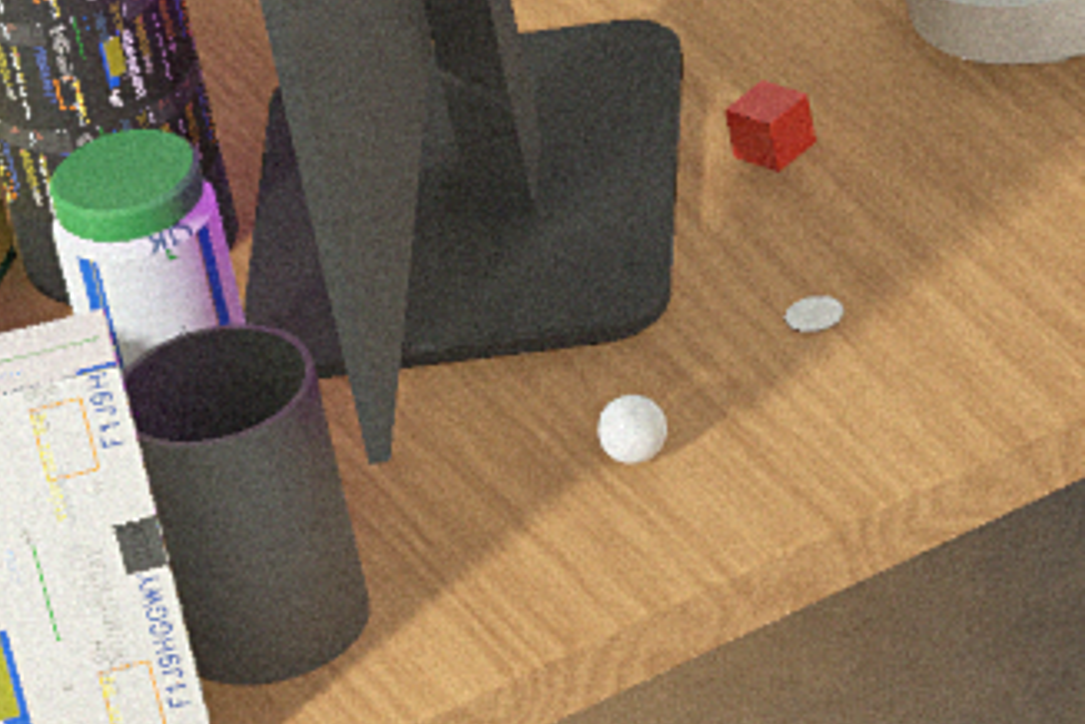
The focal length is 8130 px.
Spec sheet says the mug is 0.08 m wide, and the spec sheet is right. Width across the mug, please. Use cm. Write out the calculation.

Actual size ~ 8.0 cm (from the question)
No estimate is needed, so the answer is 8.0 cm.
